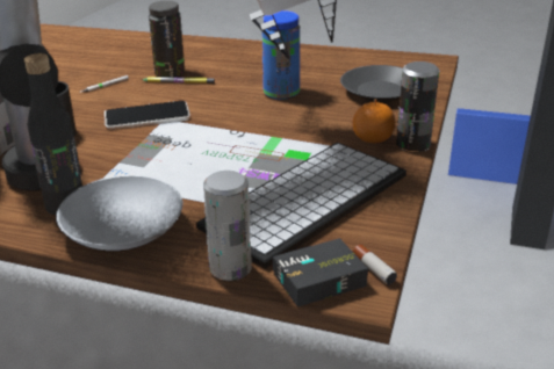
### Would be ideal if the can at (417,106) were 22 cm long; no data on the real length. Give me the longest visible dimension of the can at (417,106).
approximately 14.1 cm

